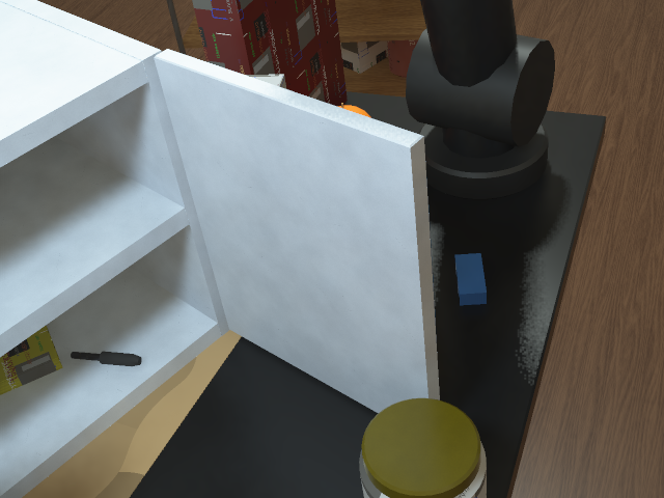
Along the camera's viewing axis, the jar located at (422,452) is 59 centimetres out.
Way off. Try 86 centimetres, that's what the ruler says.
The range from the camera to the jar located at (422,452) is 86 centimetres.
